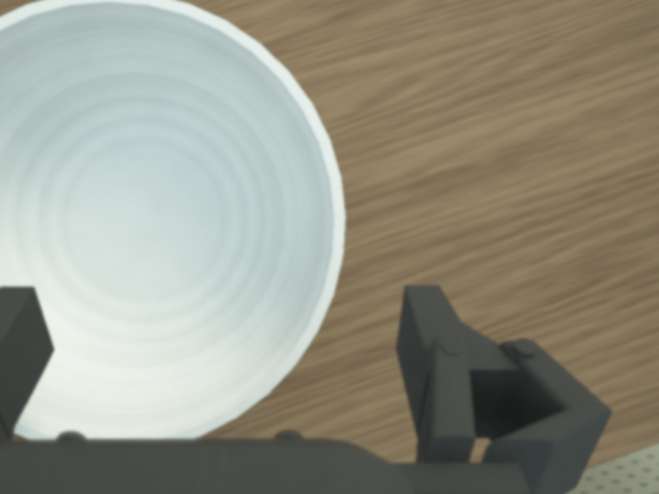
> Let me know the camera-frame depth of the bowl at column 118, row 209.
7.2 inches
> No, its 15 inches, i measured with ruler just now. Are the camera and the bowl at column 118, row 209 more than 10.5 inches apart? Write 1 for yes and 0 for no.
1
